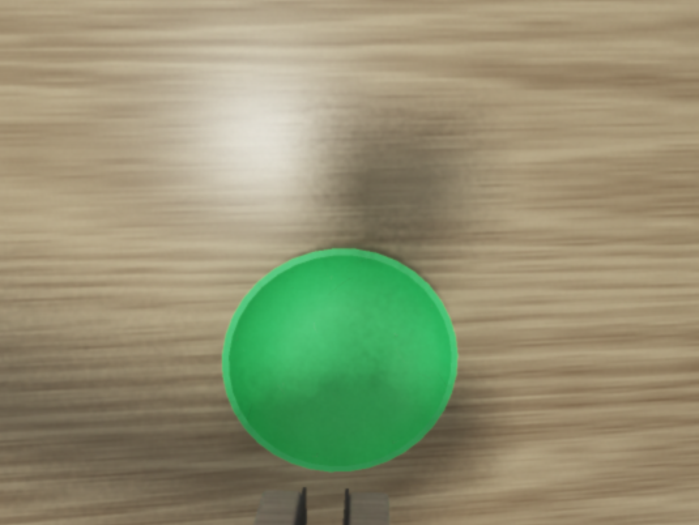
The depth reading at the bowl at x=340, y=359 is 28 cm.
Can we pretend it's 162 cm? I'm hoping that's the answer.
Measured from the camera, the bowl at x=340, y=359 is 28 cm away.
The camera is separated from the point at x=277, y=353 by 28 cm.
